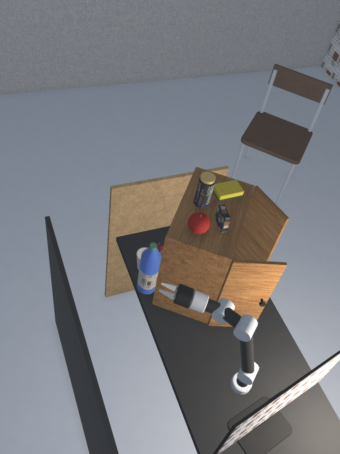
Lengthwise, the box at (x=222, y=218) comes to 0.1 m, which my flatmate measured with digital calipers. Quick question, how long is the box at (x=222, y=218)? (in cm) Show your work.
Real size = 10.0 cm (your figure)
So the length is 10.0 cm.
